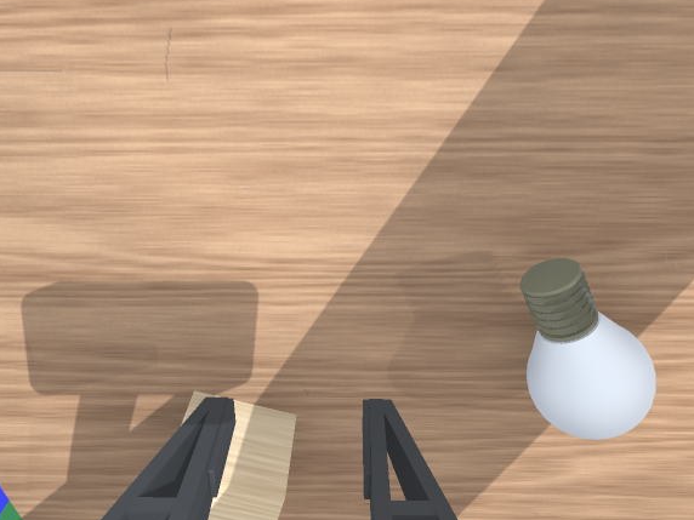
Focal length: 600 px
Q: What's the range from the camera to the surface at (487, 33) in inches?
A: About 4.8 inches.
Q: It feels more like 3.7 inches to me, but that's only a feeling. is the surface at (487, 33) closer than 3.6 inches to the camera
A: No.
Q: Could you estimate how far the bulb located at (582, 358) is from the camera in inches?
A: About 5.1 inches.
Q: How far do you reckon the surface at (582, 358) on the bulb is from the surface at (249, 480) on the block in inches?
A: About 3.3 inches.
